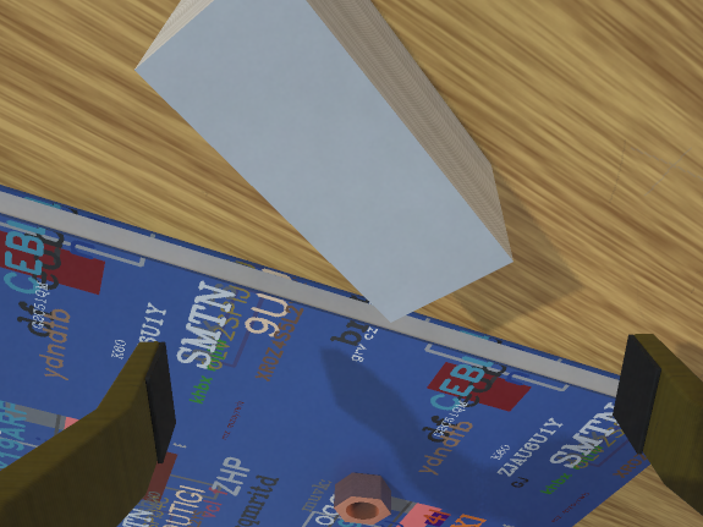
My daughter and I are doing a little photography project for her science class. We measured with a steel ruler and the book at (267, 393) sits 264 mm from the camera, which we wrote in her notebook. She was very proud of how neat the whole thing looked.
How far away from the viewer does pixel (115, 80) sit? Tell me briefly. The depth of pixel (115, 80) is 194 mm.
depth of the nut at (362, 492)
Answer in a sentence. The z-distance from the camera to the nut at (362, 492) is 292 mm.
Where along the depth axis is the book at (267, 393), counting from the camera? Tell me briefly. The scene depth at the book at (267, 393) is 264 mm.
